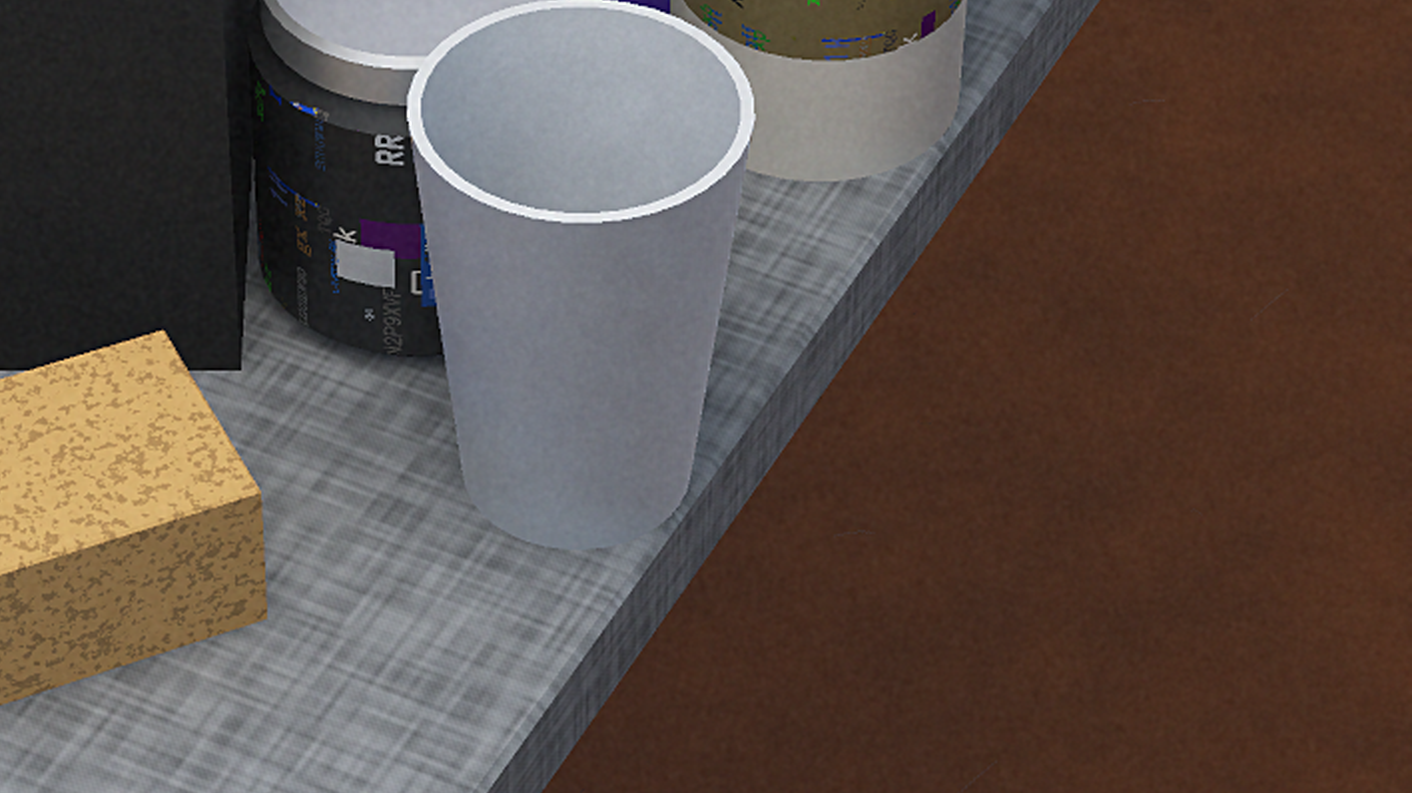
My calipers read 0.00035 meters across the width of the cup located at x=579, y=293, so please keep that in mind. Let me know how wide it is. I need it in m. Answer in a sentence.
About 0.068 meters, going by the photo. Is 0.00035 meters a typo?

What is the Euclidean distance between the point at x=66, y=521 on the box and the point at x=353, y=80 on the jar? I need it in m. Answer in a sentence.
My estimate is 0.126 meters.

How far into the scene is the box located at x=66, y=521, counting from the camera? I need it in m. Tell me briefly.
1.114 meters from the camera.

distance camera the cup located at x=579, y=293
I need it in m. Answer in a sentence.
It's about 1.102 meters away.

